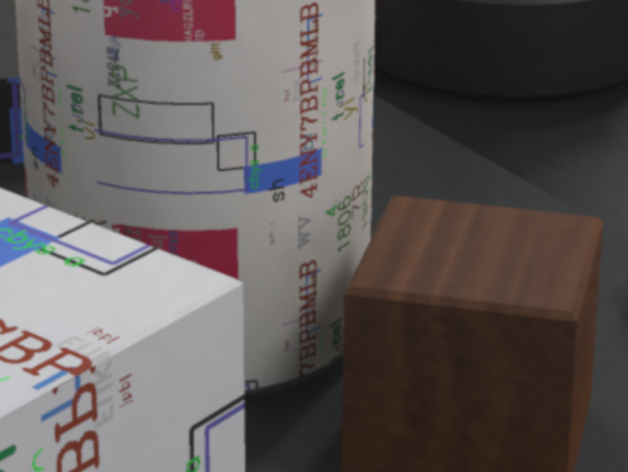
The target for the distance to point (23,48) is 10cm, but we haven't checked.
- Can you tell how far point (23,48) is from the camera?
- I'd estimate 41.4cm.
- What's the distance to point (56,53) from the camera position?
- Roughly 40.1cm from the viewpoint.
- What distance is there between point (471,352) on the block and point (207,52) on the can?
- Approximately 7.5cm.
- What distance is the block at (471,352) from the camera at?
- 38.2cm from the camera.
